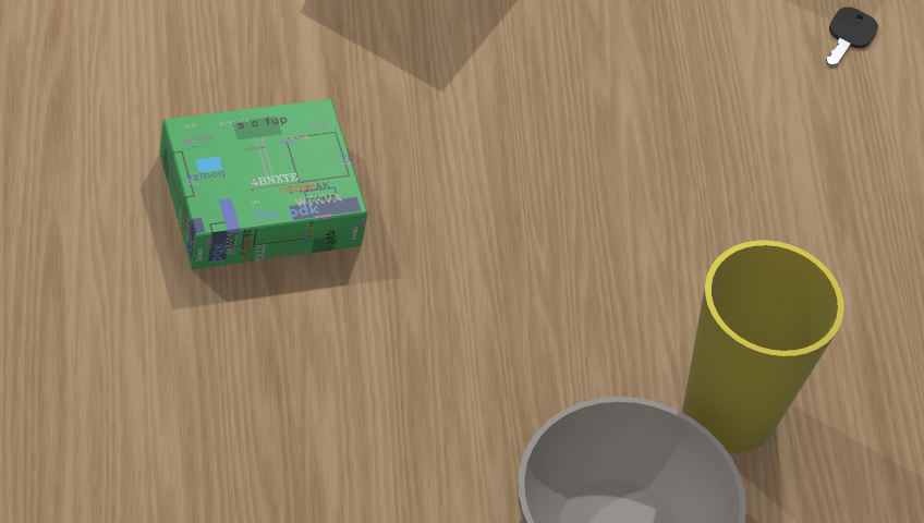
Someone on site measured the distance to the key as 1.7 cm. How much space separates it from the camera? 1.7 cm can't be right. It looks like about 1.69 meters.
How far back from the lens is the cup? roughly 1.5 meters
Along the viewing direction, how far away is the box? roughly 1.53 meters
